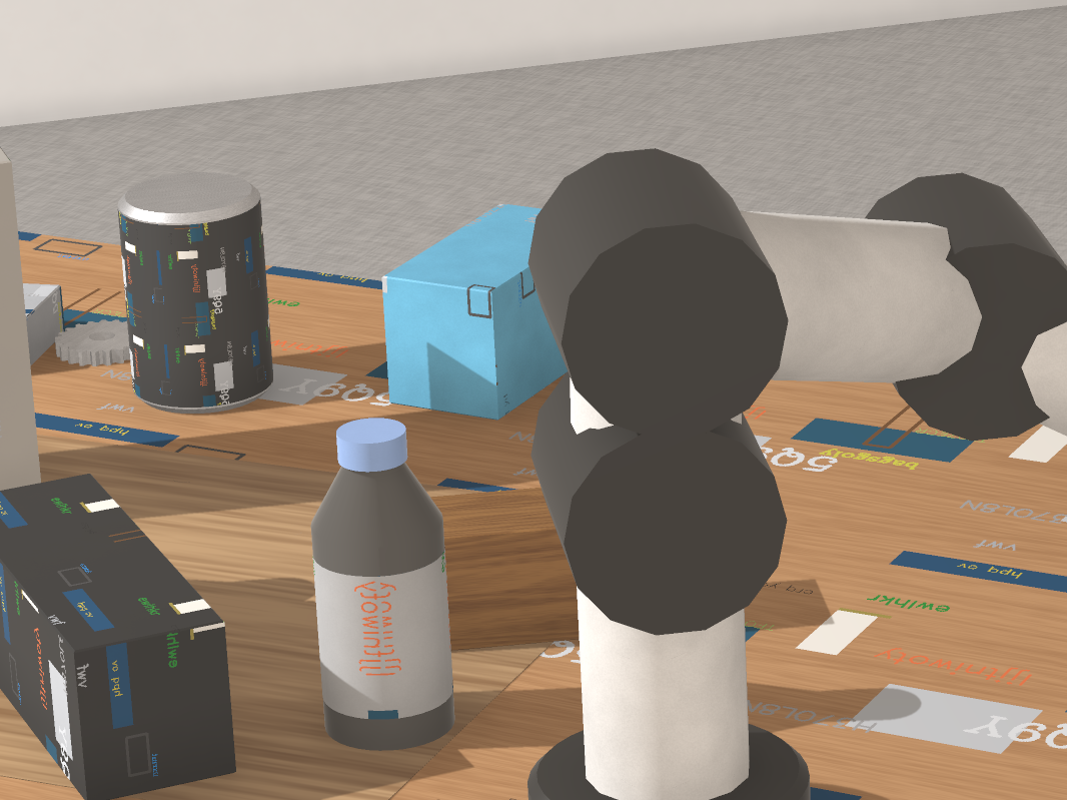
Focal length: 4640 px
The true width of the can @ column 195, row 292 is 0.07 m.
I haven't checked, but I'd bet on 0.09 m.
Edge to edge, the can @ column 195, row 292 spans 0.07 m.
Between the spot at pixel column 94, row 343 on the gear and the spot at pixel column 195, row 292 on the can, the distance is 0.13 m.
